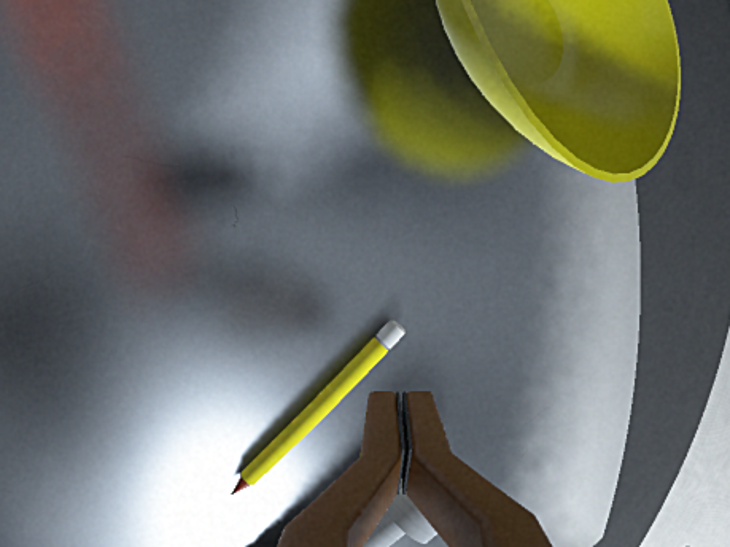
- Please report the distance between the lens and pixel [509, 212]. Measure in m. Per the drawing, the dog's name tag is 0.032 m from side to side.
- 0.156 m
